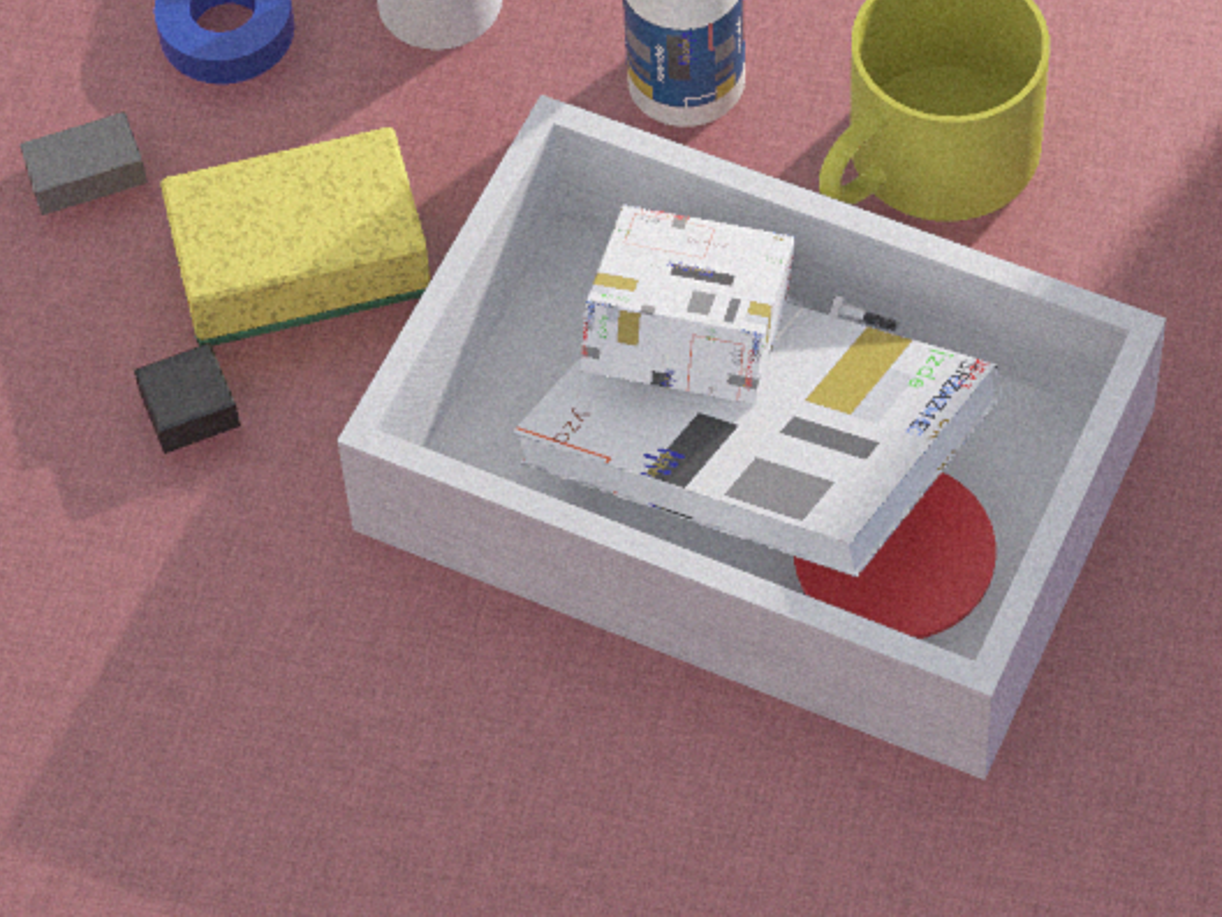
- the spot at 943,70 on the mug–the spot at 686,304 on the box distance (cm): 24
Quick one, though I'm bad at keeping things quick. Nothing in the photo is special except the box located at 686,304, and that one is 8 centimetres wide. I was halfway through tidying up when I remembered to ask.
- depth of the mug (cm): 190
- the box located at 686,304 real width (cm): 8
